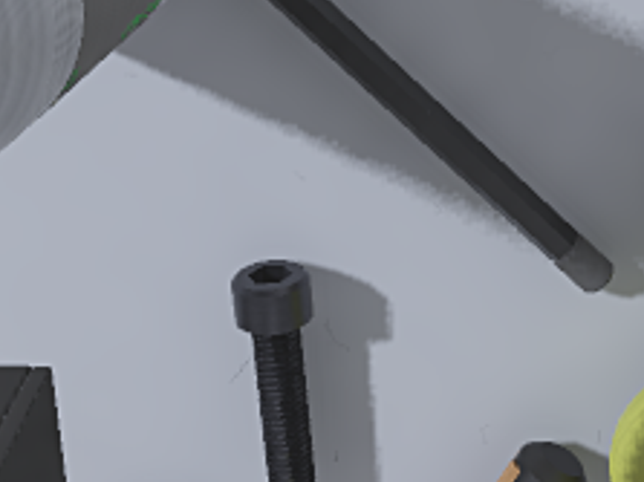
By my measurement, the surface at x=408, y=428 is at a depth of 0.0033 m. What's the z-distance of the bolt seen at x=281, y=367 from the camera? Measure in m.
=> 0.227 m
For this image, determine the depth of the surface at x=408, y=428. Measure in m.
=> I think there's been a mix-up: it looks like 0.244 m, not 0.0033 m.
